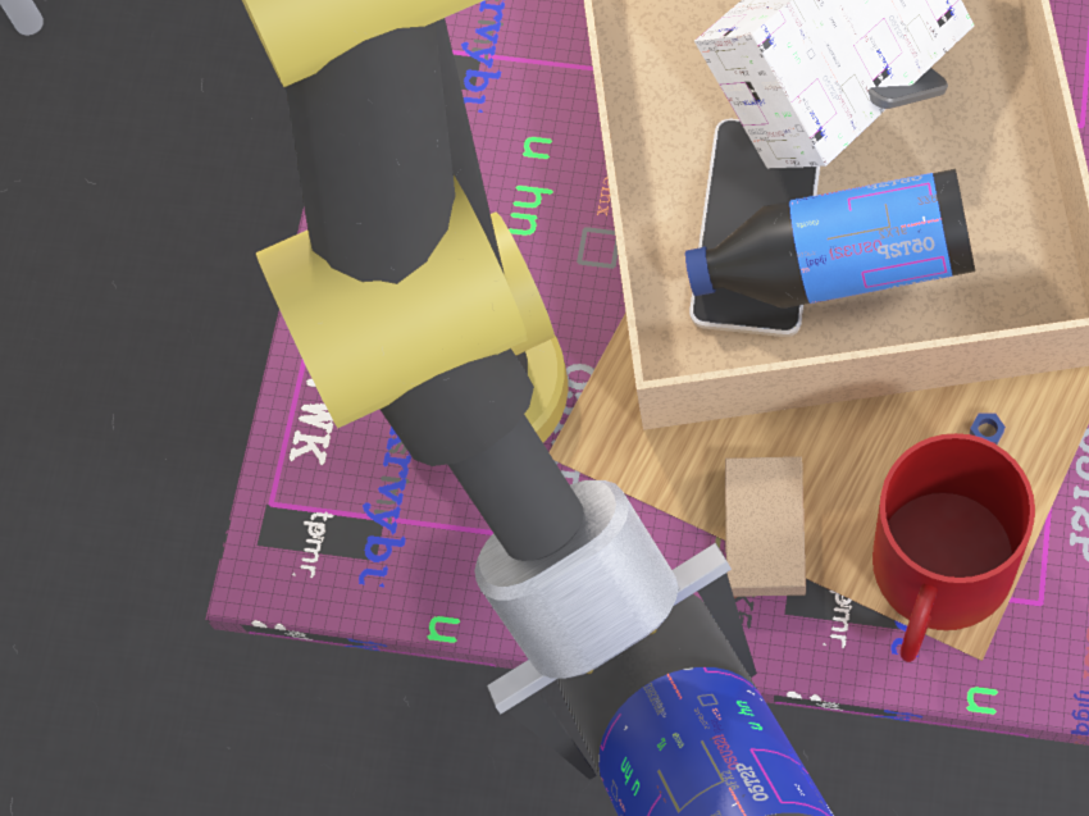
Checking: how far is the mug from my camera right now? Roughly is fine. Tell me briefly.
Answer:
It's 1.4 metres away.
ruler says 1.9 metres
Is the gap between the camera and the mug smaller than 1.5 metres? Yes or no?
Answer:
no
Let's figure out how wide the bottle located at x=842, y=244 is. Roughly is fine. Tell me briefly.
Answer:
0.1 metres wide.
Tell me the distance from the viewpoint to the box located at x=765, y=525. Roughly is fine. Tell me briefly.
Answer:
The depth is 1.9 metres.
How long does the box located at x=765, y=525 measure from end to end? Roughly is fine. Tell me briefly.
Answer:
0.1 metres.
